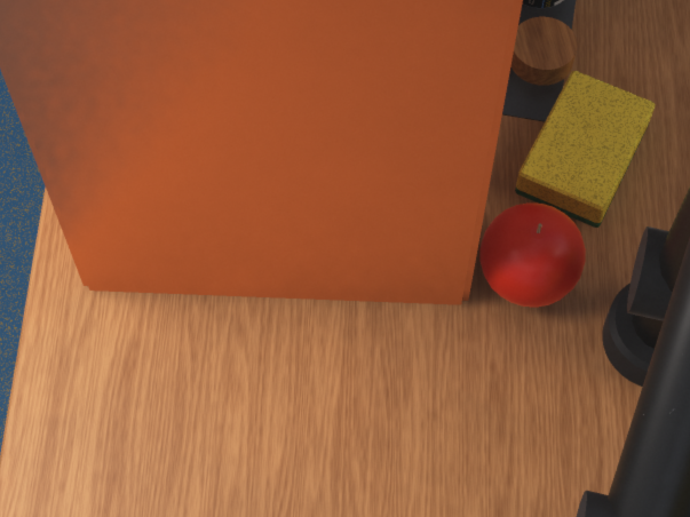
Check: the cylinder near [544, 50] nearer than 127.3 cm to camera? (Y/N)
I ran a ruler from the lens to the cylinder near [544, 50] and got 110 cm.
Y.
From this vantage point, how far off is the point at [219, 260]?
Roughly 97.3 cm.
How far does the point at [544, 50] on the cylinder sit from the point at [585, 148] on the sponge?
Roughly 10 cm.
